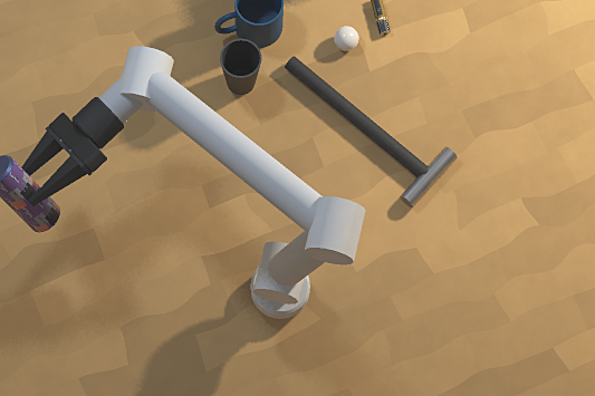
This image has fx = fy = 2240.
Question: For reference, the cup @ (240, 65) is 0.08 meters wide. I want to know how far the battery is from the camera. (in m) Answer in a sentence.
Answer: It's 4.78 meters away.

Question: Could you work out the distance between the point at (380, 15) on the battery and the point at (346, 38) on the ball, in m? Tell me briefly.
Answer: Straight line: 0.1 meters.

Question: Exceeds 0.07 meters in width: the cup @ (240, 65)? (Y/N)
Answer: Y

